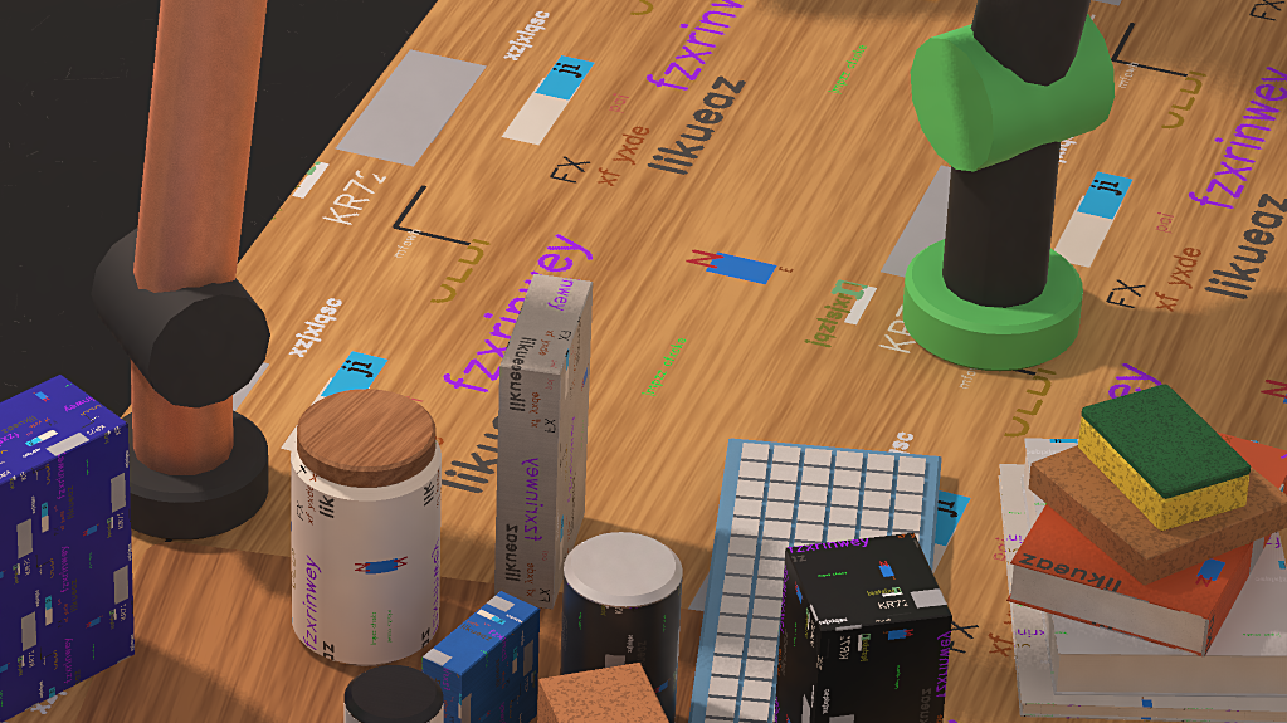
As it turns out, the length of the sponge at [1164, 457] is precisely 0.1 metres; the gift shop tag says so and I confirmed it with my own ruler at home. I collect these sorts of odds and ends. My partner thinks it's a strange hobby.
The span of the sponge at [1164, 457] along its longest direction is 0.1 metres.
